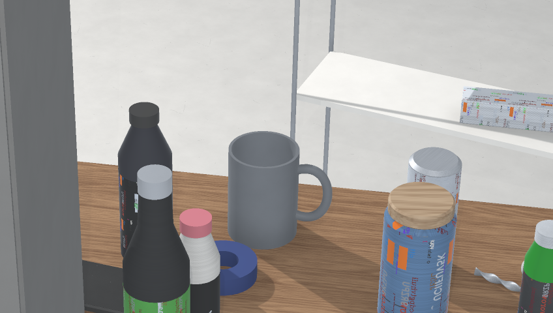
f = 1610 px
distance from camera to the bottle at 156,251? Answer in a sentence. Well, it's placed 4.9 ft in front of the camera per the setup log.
The distance from the camera to the bottle at 156,251 is 4.9 ft.
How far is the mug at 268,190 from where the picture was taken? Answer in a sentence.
Relative to the camera, the mug at 268,190 sits at a depth of 5.8 ft.
